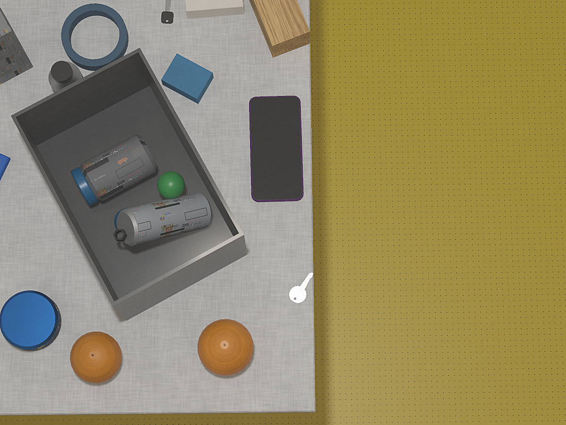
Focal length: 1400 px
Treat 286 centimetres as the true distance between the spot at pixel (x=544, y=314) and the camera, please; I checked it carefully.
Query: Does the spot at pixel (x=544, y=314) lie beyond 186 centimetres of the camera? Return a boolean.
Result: true
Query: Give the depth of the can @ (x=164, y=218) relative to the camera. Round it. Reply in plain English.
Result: In camera coordinates, the can @ (x=164, y=218) has a depth of 197 centimetres.
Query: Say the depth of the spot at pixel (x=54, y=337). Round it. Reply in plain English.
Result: Relative to the camera, the spot at pixel (x=54, y=337) sits at a depth of 202 centimetres.
